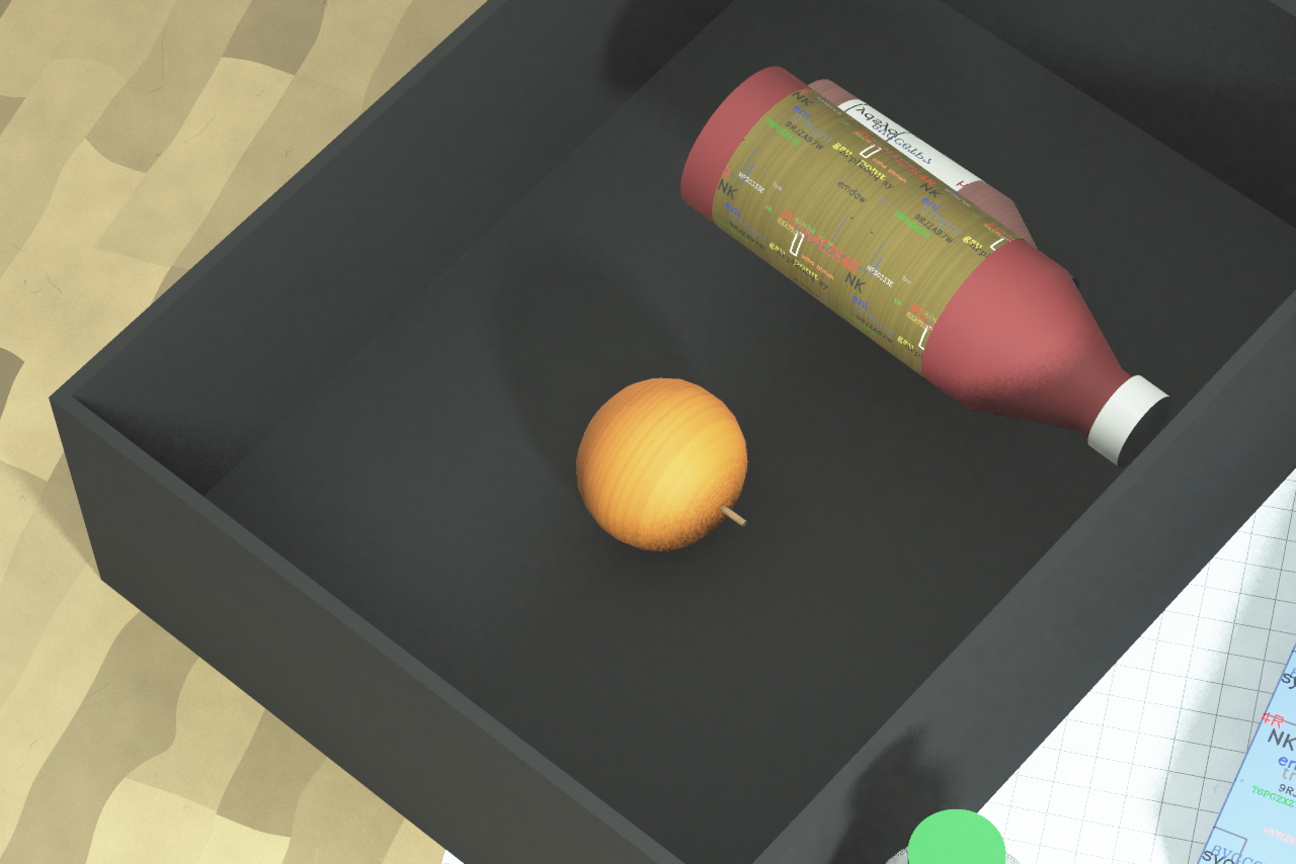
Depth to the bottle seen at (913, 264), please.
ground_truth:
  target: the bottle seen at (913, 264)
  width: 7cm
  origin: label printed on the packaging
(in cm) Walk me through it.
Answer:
True span ≈ 7.0 cm (your figure)
Endpoints: (882, 346), (981, 209)
Span in the image = √((981 − 882)² + (346 − 209)²) = 169 px
Focal length ≈ 4290 px
Distance from the camera = focal length × true span ÷ span in the image = 4290 × 7.0 ÷ 169 = 177.7 cm
